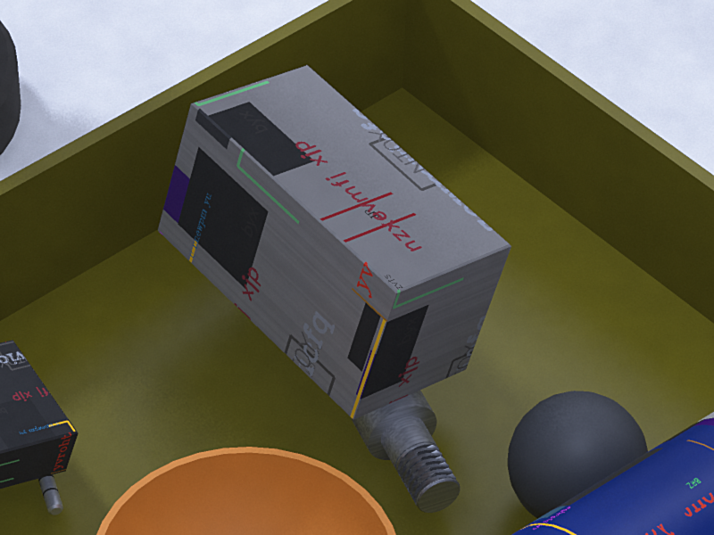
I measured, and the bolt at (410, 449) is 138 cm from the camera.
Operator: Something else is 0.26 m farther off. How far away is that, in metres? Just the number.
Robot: 1.64
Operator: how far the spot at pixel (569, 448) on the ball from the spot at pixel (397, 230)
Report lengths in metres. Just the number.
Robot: 0.134
